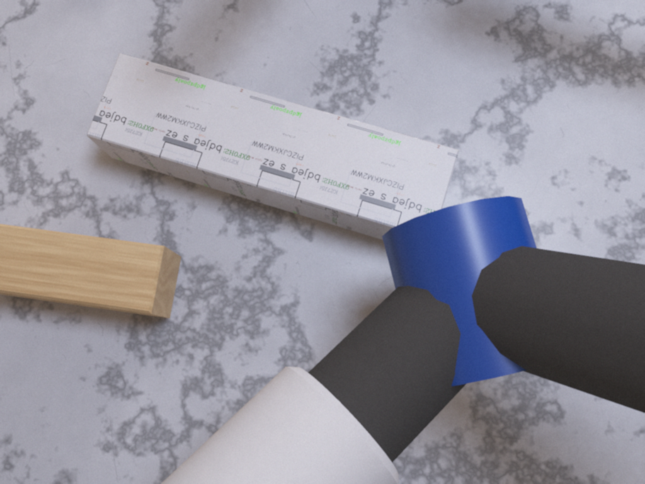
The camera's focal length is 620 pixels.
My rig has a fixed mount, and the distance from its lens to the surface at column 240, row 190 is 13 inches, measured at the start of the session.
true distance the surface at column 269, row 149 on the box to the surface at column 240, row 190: 1.2 inches
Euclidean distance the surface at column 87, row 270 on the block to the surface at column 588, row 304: 9.1 inches
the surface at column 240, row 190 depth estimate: 13 inches
